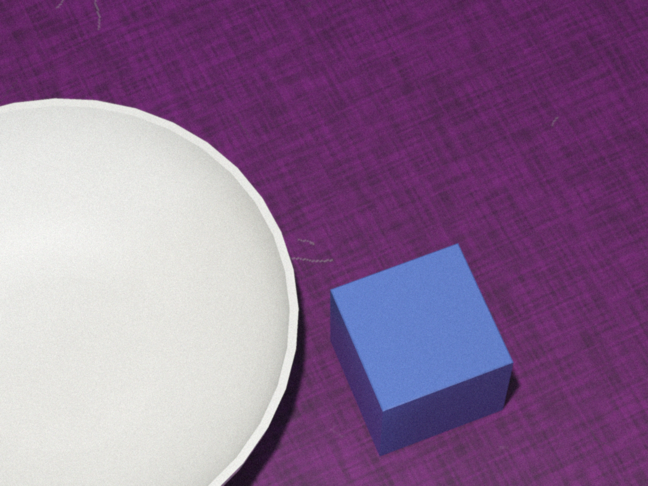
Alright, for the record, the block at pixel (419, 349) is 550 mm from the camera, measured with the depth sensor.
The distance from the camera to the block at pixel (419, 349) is 550 mm.
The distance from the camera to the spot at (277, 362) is 560 mm.
